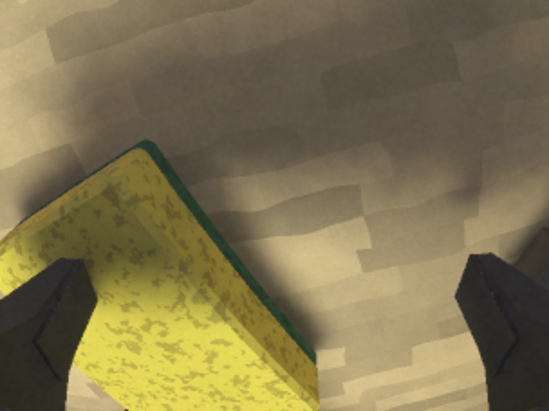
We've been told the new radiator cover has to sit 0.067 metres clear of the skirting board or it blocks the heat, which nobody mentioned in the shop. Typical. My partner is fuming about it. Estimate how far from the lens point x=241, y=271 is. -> About 0.122 metres.
